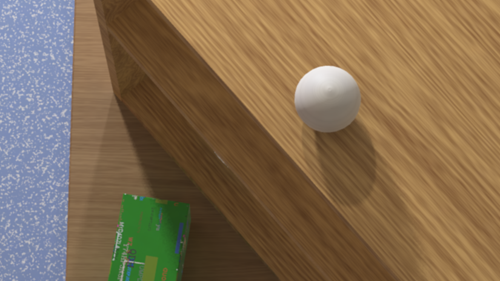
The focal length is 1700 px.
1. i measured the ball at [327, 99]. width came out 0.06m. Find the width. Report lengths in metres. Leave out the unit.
0.06
